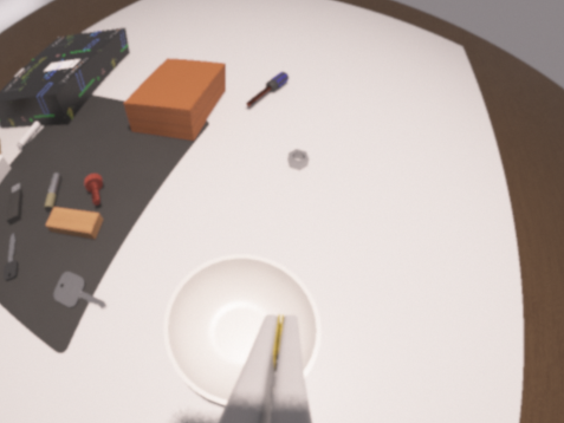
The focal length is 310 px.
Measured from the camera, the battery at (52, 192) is 26 centimeters away.
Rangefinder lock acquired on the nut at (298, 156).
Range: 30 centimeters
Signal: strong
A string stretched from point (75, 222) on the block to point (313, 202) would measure 21 centimeters.
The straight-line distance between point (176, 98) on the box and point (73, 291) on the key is 20 centimeters.
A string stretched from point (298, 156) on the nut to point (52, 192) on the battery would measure 25 centimeters.
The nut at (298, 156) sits 30 centimeters from the camera.
